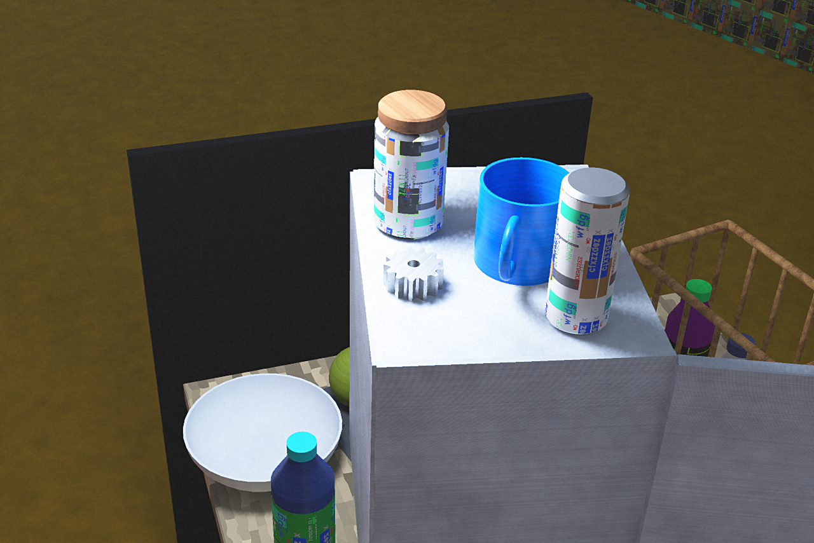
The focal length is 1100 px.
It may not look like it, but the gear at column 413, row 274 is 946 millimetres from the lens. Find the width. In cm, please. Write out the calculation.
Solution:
Depth = 94.6 cm (given)
Edge pixels: (383, 272), (442, 275)
Span in the image = sqrt((442 - 383)**2 + (275 - 272)**2) = 59 px
Physical span = depth * span in the image / focal length = 94.6 * 59 / 1100 = 5.1 cm
